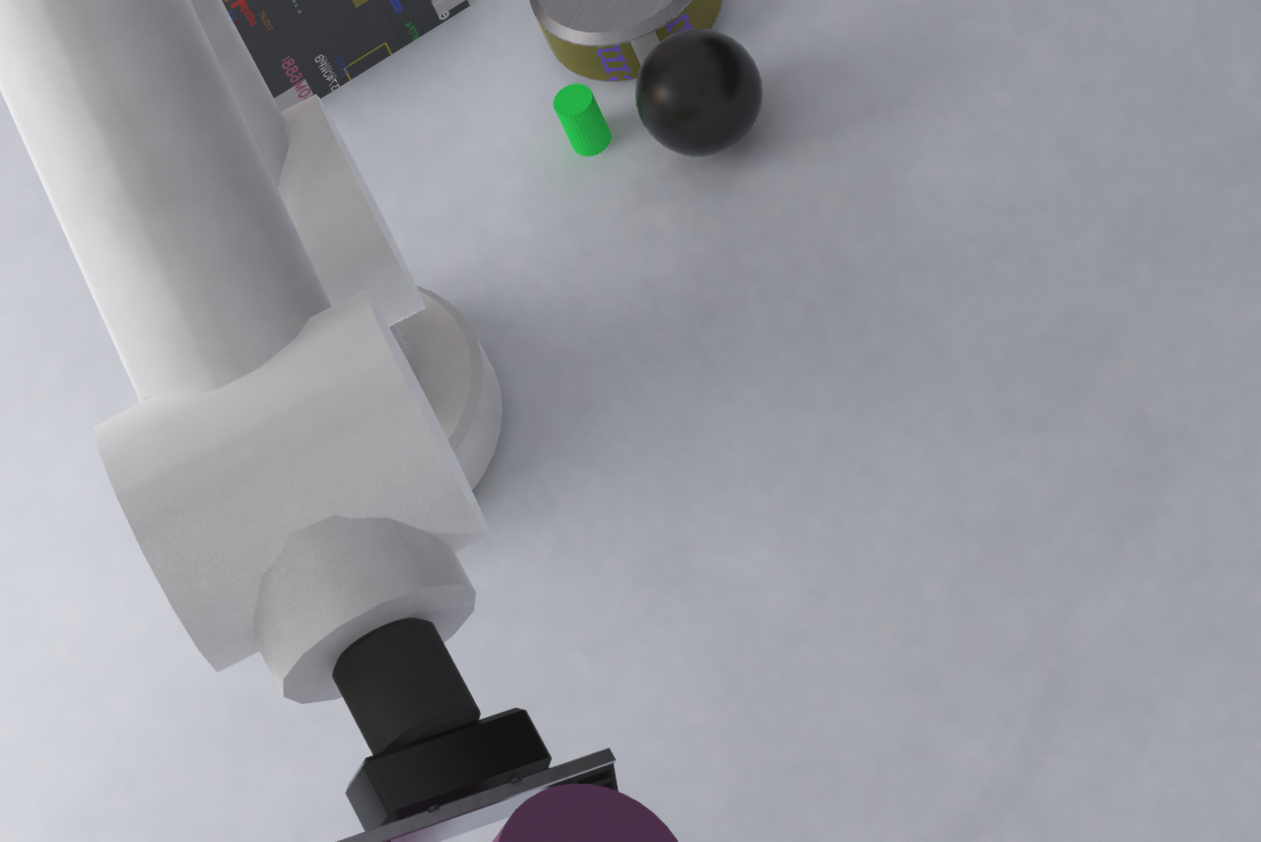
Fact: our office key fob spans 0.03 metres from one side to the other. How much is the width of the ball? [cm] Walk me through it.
Depth ~ 190.5 cm
Endpoints: (635, 92), (762, 92)
Apparent span = 762 - 635 = 127 px
Focal length ~ 4330 px
Actual span = depth * apparent span / focal length = 190.5 * 127 / 4330 = 5.6 cm
